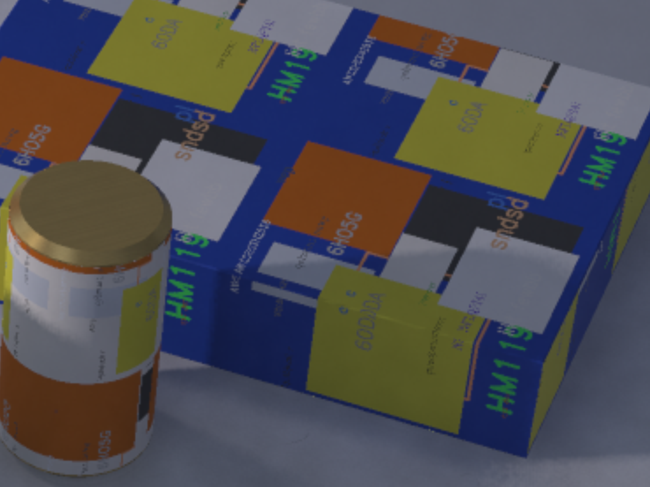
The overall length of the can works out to 0.4 feet.
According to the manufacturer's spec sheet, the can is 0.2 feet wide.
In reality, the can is 0.2 feet wide.
